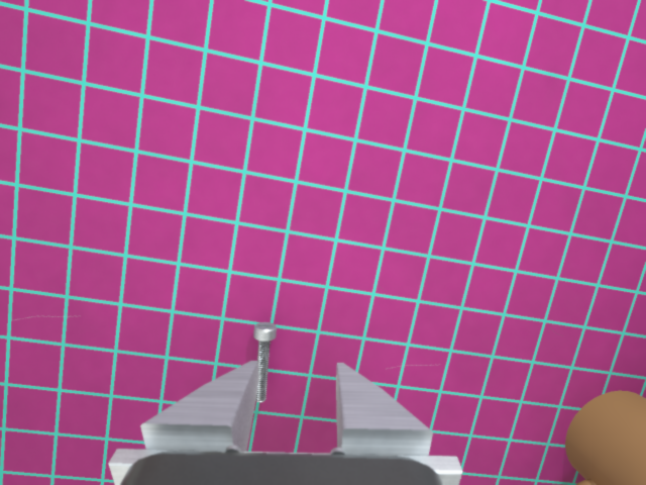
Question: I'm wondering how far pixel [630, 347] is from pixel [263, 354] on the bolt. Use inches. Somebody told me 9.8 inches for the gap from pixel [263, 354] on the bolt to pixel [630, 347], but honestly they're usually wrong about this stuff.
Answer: roughly 11.4 inches

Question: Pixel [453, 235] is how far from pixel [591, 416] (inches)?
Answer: roughly 7.3 inches

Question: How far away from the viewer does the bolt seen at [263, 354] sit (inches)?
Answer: roughly 9.2 inches

